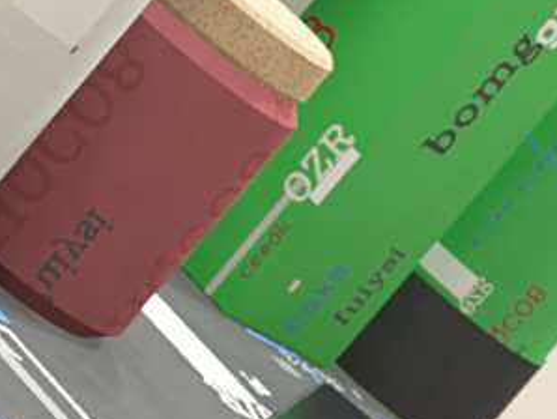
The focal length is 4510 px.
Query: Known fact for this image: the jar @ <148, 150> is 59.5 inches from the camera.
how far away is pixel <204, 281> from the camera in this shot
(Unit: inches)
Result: 70.8
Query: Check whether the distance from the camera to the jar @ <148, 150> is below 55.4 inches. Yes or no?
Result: no
